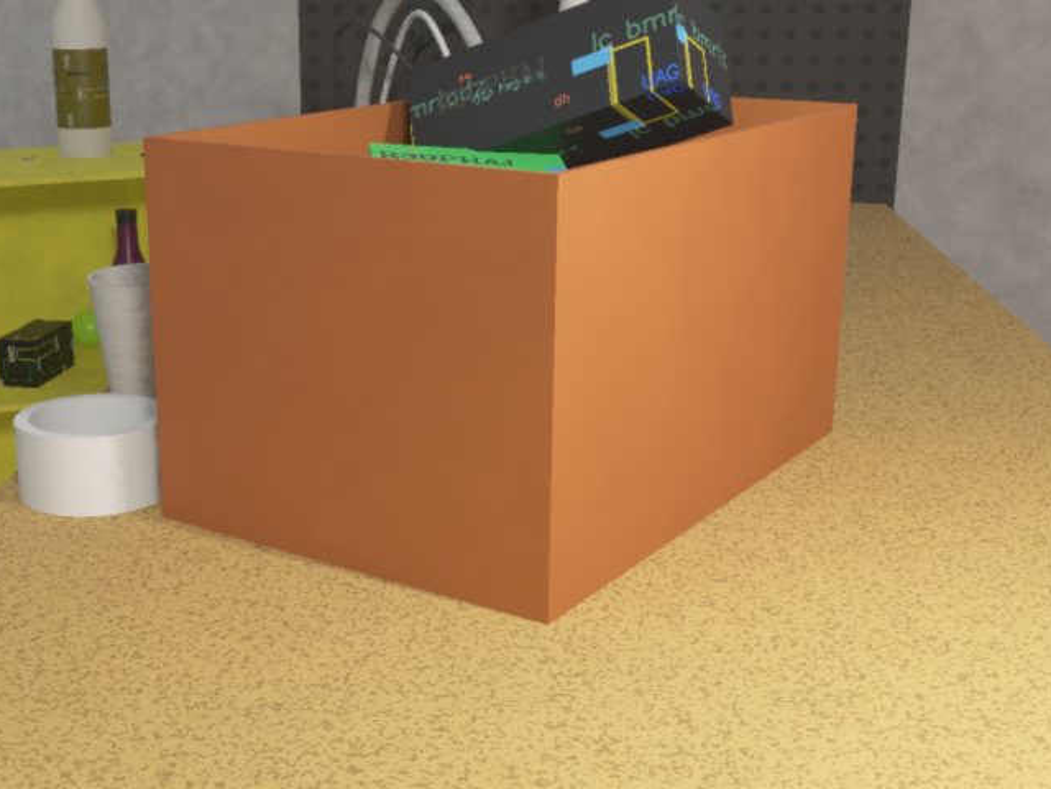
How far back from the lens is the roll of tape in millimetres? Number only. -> 892
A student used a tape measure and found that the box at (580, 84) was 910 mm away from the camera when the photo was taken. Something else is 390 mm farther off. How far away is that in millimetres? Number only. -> 1300
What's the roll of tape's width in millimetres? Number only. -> 82
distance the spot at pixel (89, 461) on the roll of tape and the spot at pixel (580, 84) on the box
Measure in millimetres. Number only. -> 362
